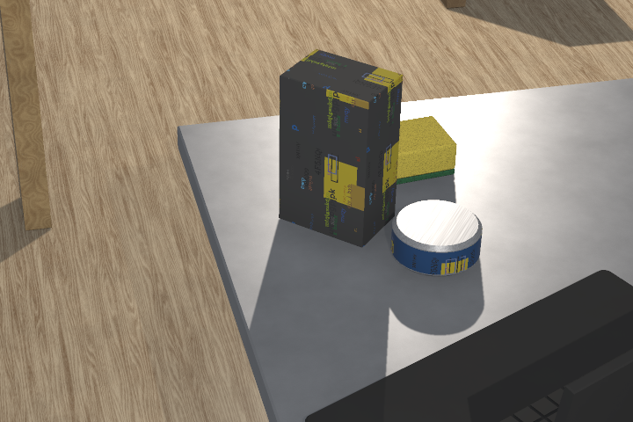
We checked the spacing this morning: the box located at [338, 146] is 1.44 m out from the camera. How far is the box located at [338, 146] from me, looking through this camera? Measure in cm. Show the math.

Depth = 144.0 cm (from the question)
No estimate is needed, so the answer is 144.0 cm.
